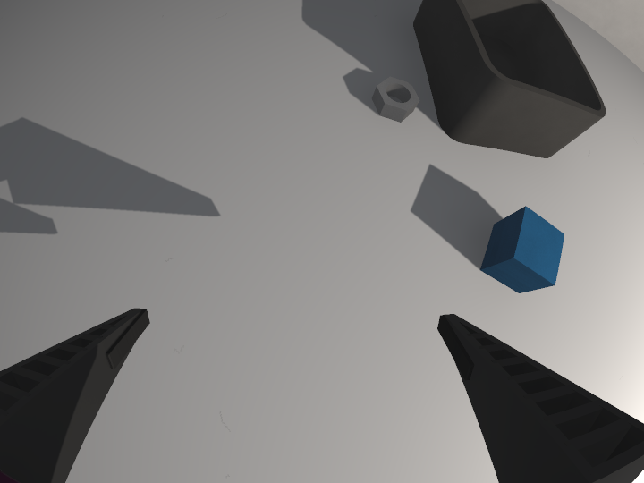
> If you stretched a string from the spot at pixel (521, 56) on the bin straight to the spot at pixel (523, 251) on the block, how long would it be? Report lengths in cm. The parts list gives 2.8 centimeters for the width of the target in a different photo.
21
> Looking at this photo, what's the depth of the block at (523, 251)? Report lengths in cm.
15
